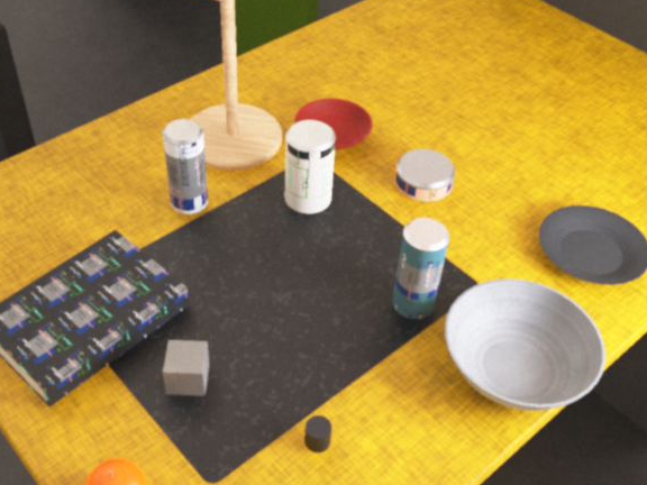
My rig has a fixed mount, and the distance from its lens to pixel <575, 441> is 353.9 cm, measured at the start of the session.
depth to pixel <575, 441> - 353.9 cm
